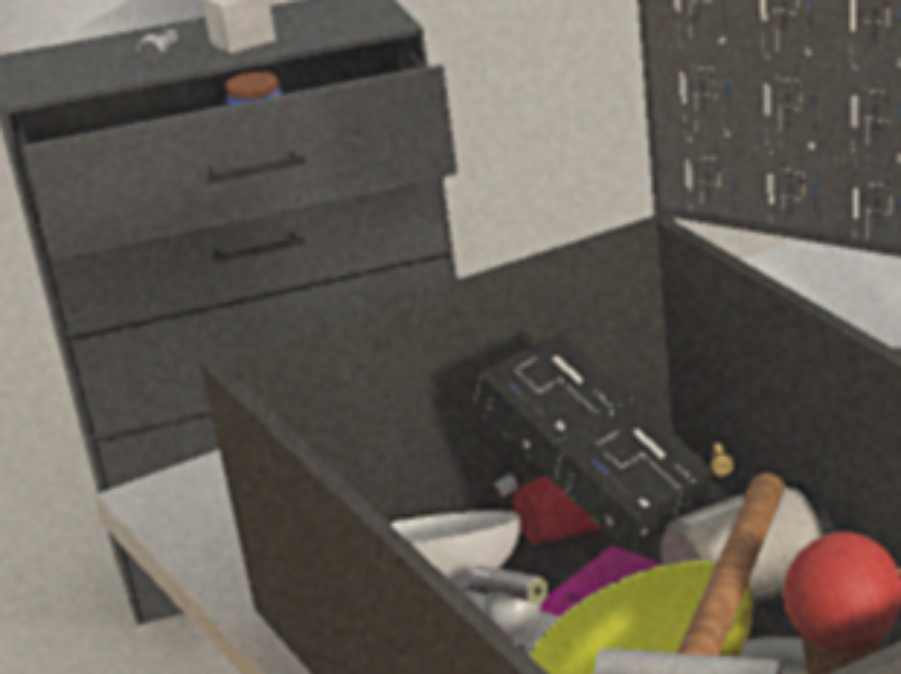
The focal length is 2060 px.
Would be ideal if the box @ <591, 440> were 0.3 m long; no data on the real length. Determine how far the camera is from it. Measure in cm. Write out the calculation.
Physical size ≈ 17.7 cm
Endpoints: (508, 360), (676, 516)
Apparent size = √((676 − 508)² + (516 − 360)²) = 229 px
Depth = focal length × physical size / apparent size = 2060 × 17.7 / 229 = 159.2 cm
